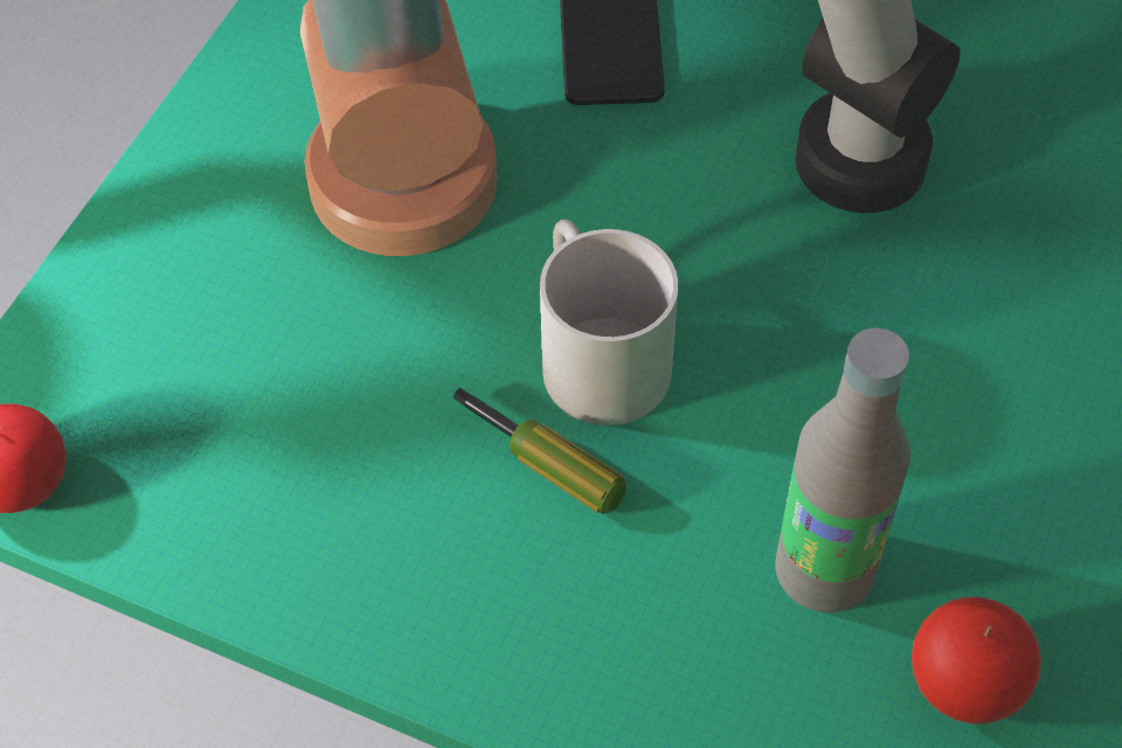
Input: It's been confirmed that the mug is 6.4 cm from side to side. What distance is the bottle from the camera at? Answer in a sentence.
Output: The camera sees the bottle at a depth of 75.4 cm.
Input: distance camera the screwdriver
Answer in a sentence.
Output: The range from the camera to the screwdriver is 87.5 cm.
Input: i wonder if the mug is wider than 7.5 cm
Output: nope
